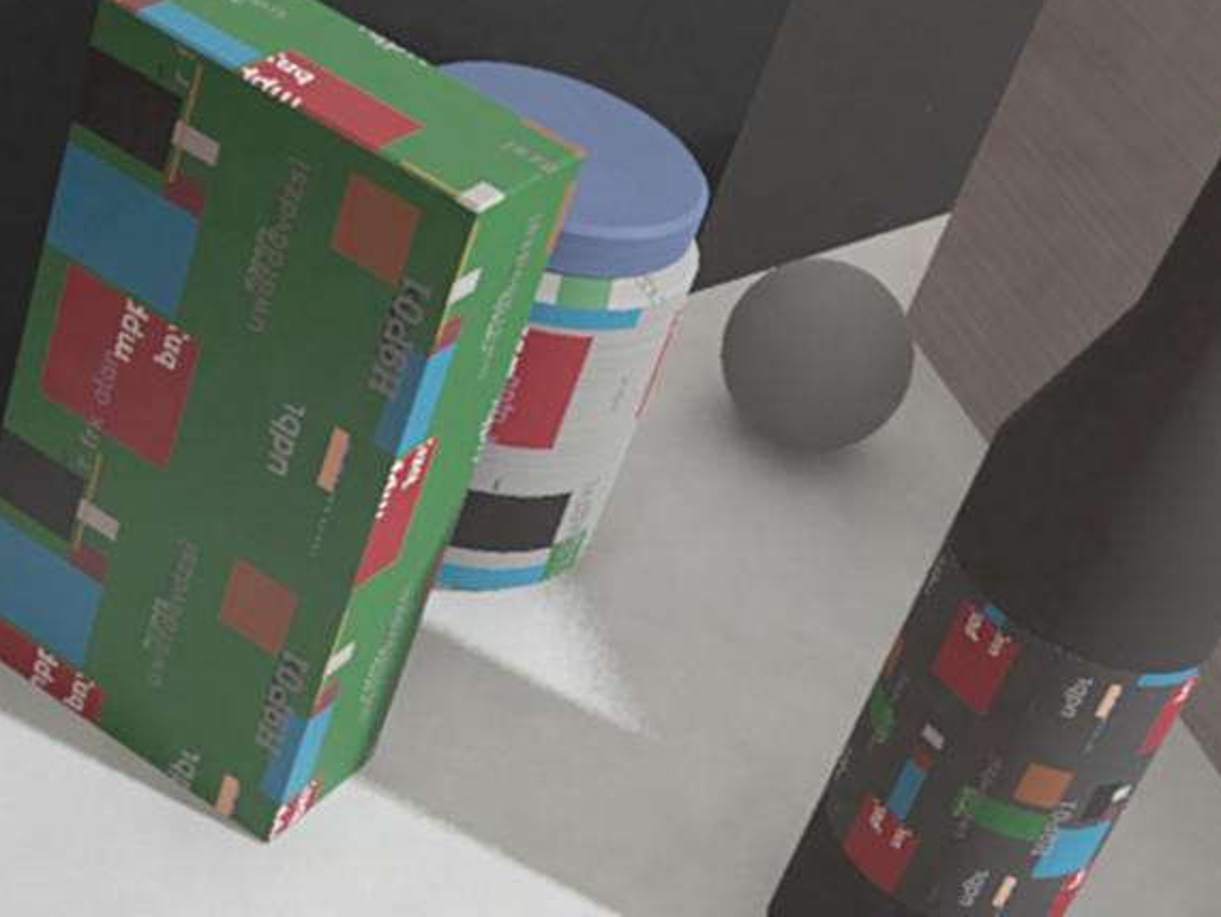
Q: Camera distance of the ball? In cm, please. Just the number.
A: 73.7
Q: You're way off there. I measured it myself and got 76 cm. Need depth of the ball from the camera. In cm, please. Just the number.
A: 76
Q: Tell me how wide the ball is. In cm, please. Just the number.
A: 5.8
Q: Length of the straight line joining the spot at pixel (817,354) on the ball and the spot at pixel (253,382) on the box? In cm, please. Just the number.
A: 26.3
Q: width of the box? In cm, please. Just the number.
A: 10.3
